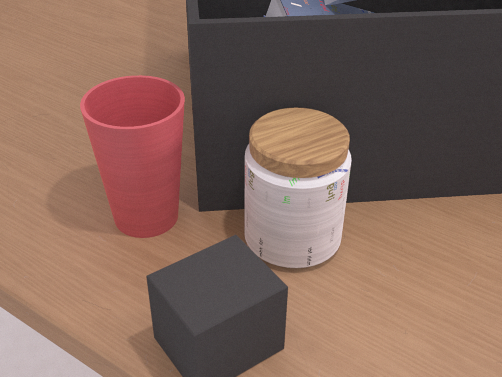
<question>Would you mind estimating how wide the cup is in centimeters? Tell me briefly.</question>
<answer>It's about 6.5 cm across.</answer>
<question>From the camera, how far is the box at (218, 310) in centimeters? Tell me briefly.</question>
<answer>Its depth is about 39.2 cm.</answer>
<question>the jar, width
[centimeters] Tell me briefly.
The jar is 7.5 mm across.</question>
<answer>Roughly 7.5 cm. The 7.5 mm figure must have the wrong number or unit.</answer>
